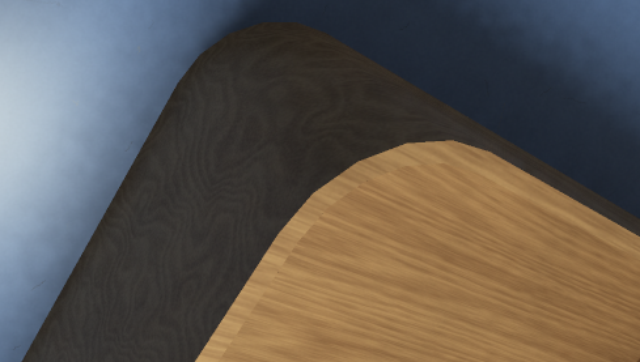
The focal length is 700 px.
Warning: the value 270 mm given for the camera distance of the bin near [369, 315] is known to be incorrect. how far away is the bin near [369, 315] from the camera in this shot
Around 253 mm.

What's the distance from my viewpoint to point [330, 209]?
Point [330, 209] sits about 223 mm away.

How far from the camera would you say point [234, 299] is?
Somewhere near 128 mm.

